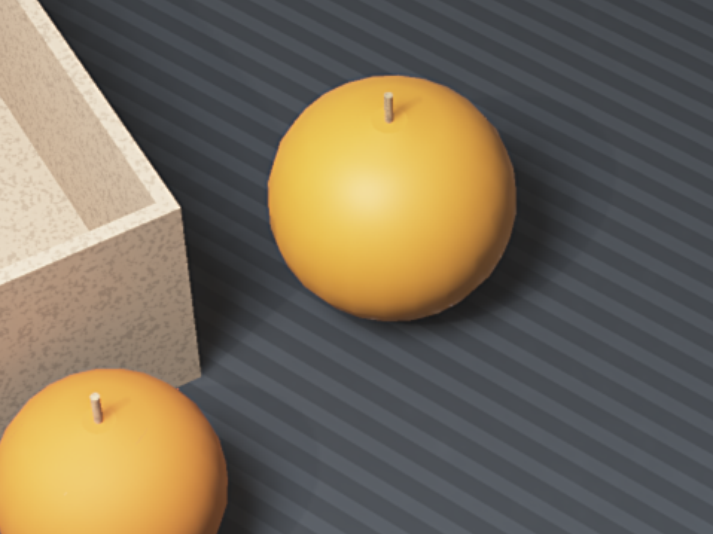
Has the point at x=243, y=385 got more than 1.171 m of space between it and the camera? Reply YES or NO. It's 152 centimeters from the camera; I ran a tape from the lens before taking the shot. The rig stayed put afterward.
YES

